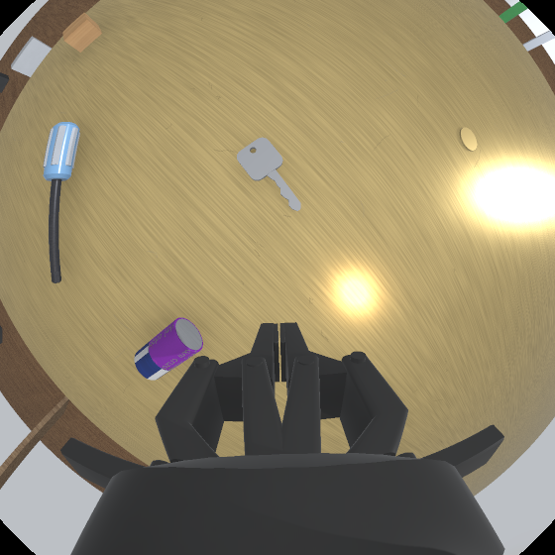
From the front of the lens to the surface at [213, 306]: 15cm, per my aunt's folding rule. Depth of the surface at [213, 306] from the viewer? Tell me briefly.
The stated value is 15cm.
